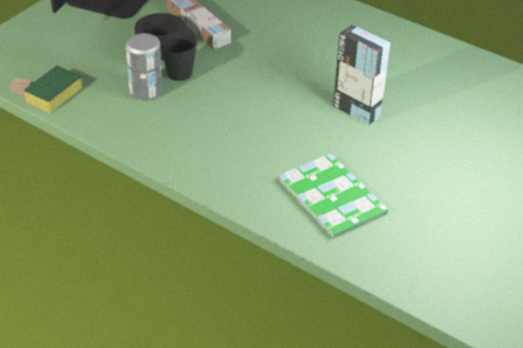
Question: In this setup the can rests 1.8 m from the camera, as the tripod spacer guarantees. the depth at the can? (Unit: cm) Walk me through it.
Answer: Depth ≈ 180.0 cm (from the question)
There's nothing to calculate: the depth is 180.0 cm.
